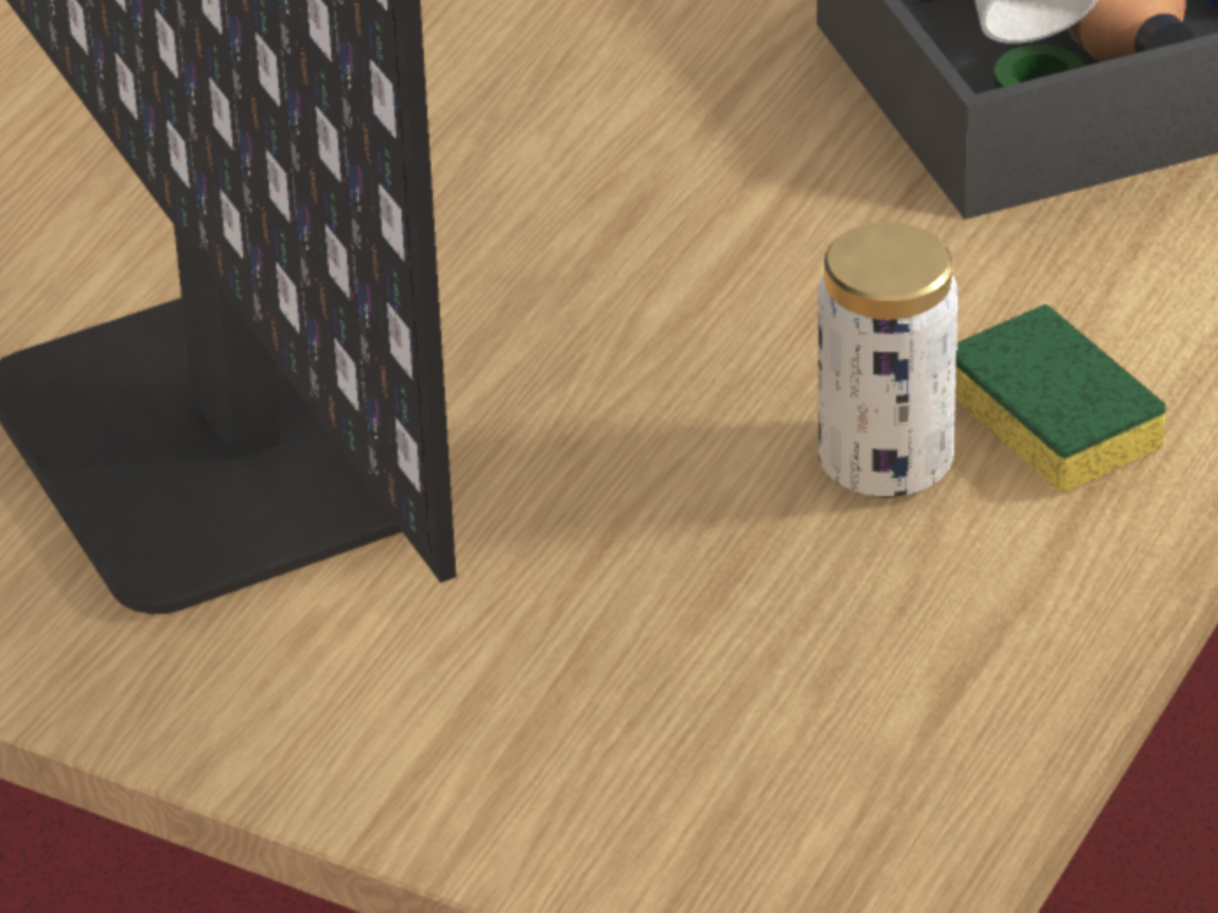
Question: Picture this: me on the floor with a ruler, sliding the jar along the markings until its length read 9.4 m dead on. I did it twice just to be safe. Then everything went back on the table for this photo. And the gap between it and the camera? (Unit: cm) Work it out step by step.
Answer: 9.4 m can't be right, so I'll go by the picture.
True span ≈ 13.9 cm
Edge pixels: (887, 222), (887, 496)
Span in the image = 496 - 222 = 274 px
Focal length ≈ 4630 px
Distance from the camera = focal length * true span / span in the image = 4630 * 13.9 / 274 = 234.9 cm
